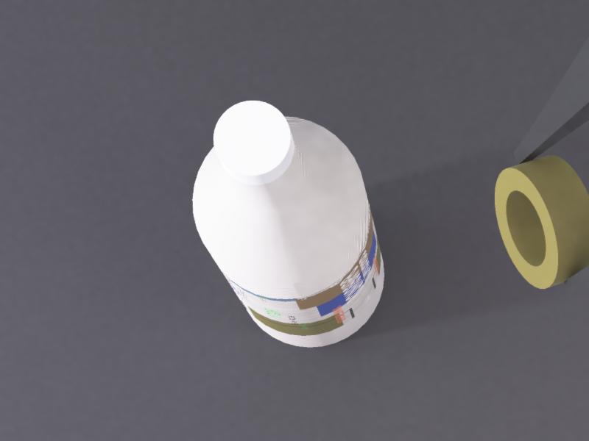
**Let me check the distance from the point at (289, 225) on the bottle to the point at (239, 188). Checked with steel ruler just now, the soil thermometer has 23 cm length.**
I'd say 4 cm.

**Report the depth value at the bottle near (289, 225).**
That's 94 cm.

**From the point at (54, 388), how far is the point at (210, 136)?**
Around 16 cm.

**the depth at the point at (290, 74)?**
It's 118 cm away.

